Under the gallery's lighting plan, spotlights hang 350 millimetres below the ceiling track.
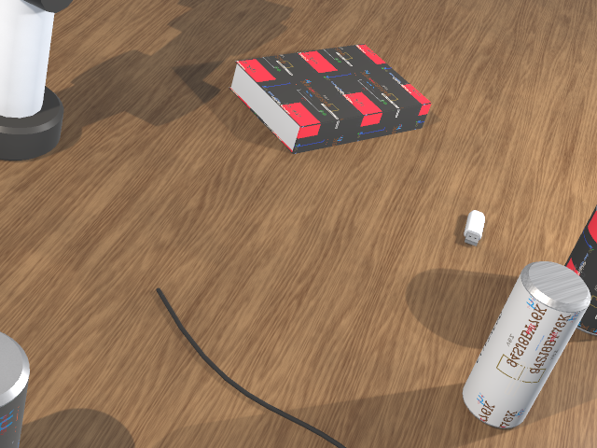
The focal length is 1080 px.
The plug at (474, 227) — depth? 1031 millimetres
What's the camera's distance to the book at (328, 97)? 1106 millimetres
